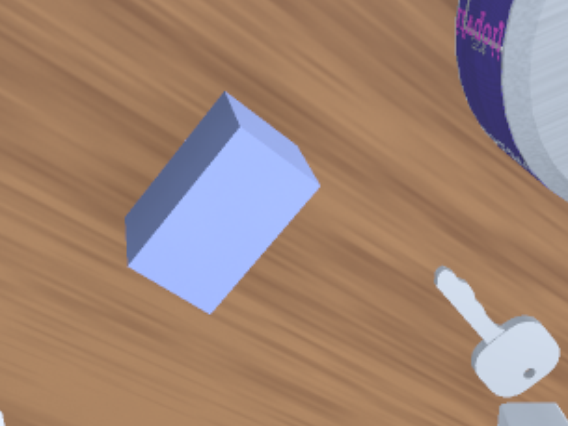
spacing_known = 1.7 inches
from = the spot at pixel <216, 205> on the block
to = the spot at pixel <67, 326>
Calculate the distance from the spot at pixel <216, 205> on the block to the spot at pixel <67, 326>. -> 1.7 inches.
